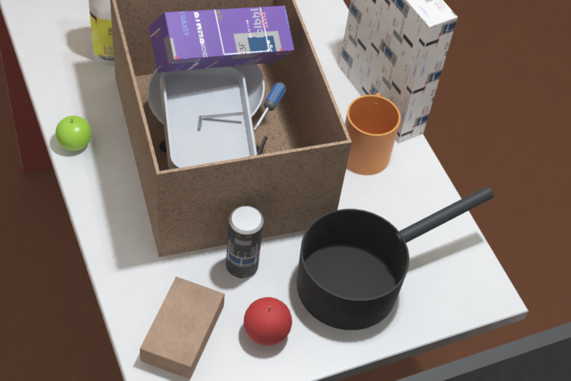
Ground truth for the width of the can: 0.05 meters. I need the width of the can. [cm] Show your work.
Actual span ≈ 5.0 cm (your figure)
No estimate is needed, so the answer is 5.0 cm.
